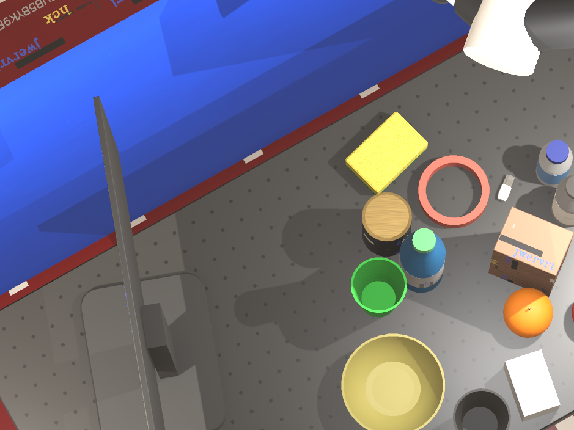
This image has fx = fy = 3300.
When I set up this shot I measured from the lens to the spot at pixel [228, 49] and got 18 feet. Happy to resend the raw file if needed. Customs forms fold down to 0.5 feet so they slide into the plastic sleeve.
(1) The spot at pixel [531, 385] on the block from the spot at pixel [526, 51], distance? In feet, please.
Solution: It comes to 2.1 feet.
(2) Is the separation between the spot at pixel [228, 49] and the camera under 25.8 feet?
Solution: yes
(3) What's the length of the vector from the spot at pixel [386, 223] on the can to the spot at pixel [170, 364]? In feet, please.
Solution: I get 1.3 feet.
